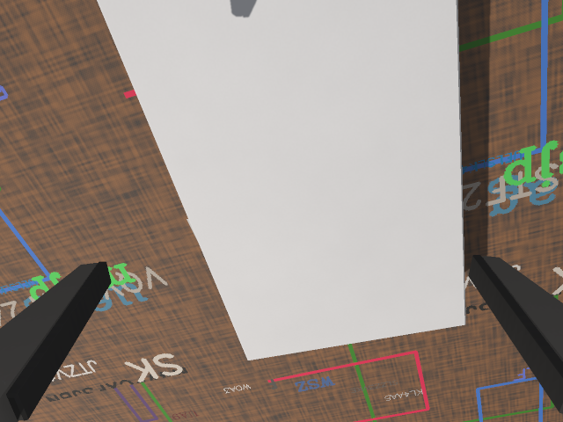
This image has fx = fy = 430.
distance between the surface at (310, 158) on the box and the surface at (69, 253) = 14.5 cm
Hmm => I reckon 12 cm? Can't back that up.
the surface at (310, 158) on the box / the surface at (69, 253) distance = 14.5 cm
